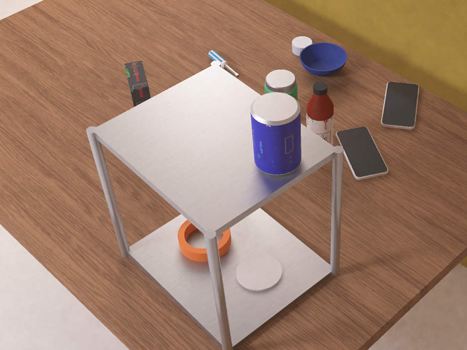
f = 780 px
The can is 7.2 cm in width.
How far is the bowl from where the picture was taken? 193.9 cm.
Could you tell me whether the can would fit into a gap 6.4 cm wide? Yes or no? no
